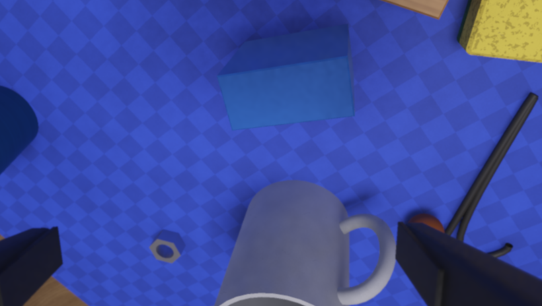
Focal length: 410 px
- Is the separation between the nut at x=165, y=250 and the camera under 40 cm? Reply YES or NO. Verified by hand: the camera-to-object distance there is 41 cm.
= NO
